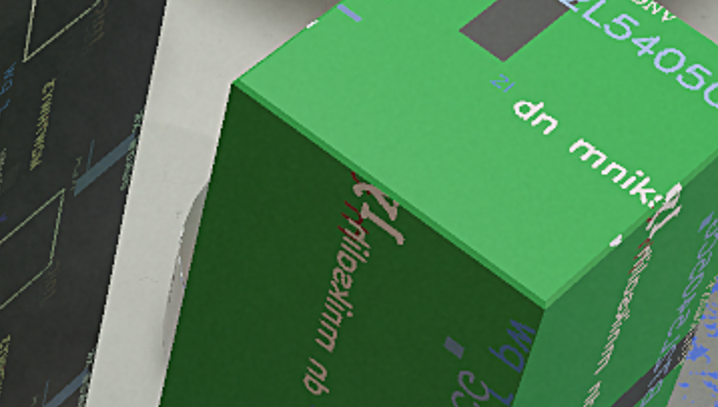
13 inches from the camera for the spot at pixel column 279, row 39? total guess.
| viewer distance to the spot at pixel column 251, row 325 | 24.1 inches |
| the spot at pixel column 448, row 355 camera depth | 22.9 inches |
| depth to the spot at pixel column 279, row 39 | 33.8 inches |
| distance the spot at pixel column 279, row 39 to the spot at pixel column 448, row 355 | 11.3 inches |
